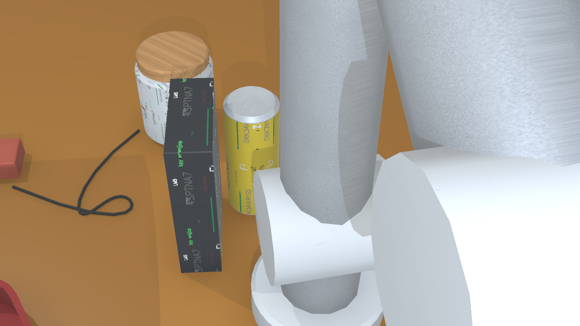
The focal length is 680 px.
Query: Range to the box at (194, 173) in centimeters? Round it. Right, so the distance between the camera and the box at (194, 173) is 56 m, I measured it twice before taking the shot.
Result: It looks closer to 56 centimetres, so I'd double-check that 56 m.
